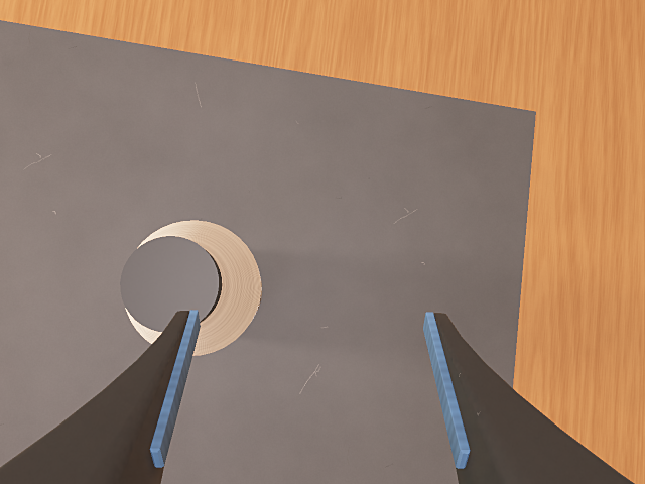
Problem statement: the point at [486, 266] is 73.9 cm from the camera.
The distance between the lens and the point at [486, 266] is 73.9 cm.
